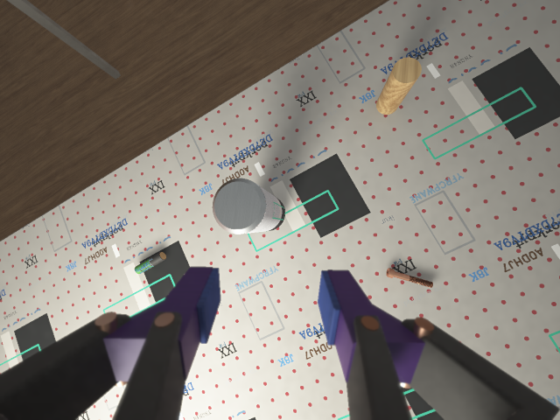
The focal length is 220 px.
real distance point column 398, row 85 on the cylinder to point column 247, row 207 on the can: 224 mm
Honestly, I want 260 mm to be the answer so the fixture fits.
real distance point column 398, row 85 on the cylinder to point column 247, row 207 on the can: 224 mm
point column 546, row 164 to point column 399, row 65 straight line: 231 mm
